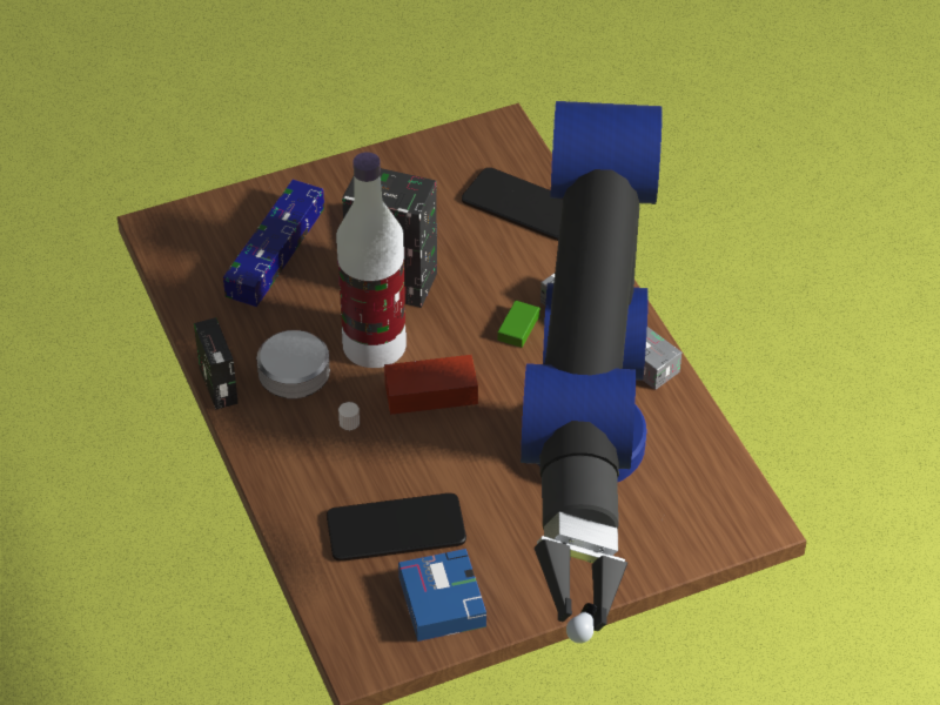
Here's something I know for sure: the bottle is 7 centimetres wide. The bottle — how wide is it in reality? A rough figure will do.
It's 7 centimetres, as stated.
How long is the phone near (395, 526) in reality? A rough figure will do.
14 centimetres.
